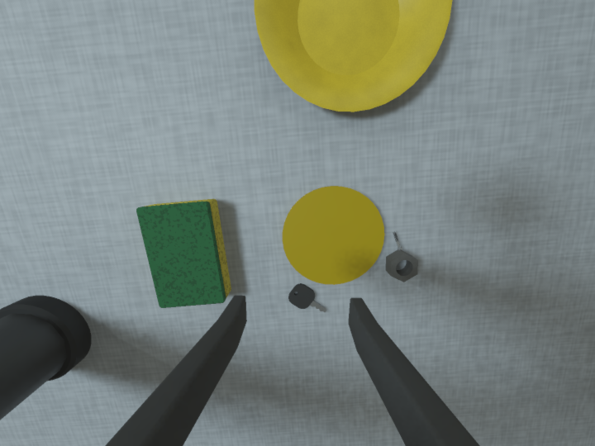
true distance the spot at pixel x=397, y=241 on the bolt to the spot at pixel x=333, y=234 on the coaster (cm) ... 6.3
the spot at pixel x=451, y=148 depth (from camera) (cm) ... 20.9
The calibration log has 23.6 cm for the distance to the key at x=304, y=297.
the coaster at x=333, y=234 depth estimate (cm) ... 22.1
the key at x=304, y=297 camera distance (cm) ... 23.6
